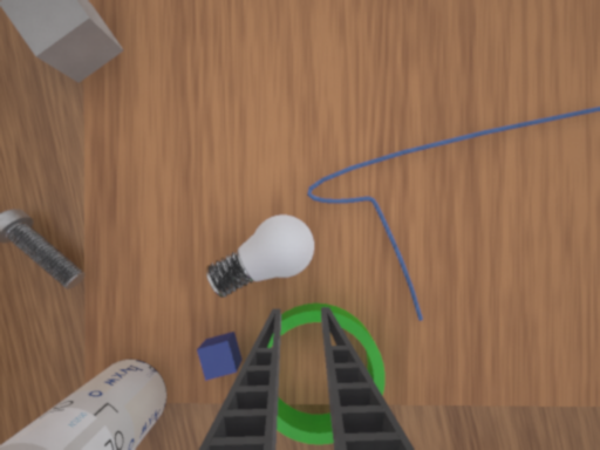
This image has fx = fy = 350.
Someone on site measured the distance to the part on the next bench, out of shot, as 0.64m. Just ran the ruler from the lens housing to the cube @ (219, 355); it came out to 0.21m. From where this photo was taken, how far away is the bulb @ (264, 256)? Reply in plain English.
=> It's 0.195m away.
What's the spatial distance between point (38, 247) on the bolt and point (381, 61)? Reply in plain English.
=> It comes to 0.244m.
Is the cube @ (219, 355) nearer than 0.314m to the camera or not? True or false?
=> true
